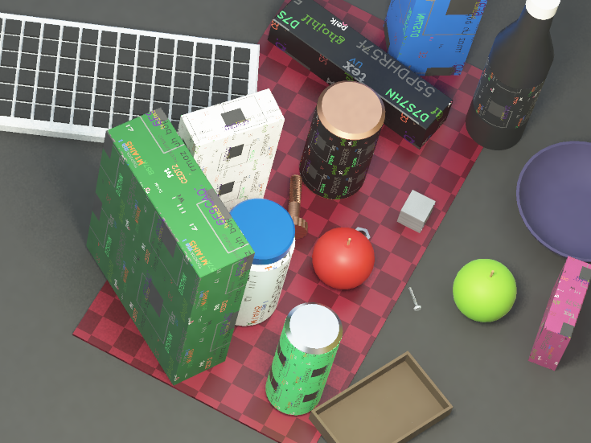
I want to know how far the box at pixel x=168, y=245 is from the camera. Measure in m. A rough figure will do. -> approx. 2.5 metres
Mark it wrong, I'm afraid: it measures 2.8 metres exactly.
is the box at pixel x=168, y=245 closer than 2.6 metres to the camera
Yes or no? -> no
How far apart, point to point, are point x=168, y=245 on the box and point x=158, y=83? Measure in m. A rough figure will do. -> approx. 0.4 metres
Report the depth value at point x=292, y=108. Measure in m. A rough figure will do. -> approx. 3.2 metres
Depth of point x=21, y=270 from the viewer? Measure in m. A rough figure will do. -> approx. 3 metres
